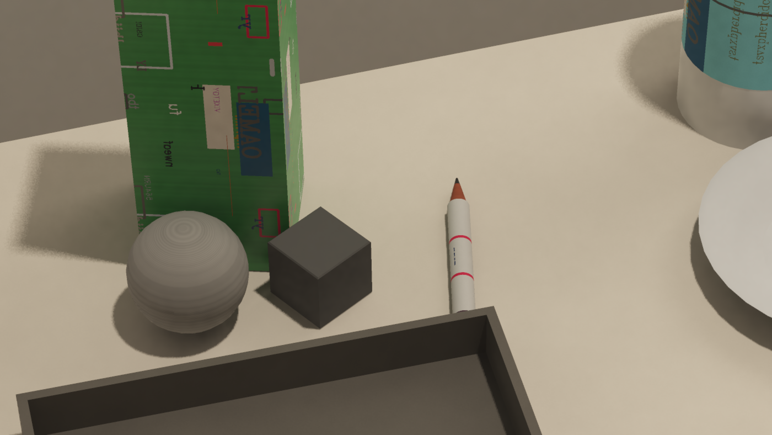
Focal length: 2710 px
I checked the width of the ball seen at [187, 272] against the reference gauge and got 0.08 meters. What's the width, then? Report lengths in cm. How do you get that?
Actual span ≈ 8.0 cm, as given
Answer: 8.0 cm
